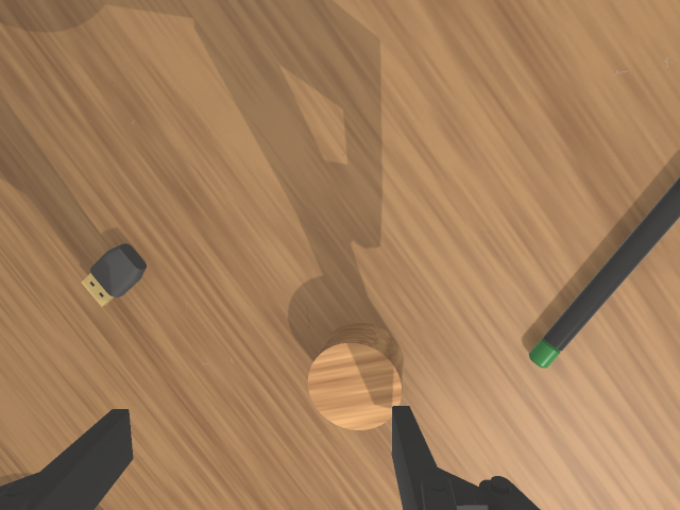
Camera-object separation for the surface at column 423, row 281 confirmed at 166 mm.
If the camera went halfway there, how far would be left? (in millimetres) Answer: 83
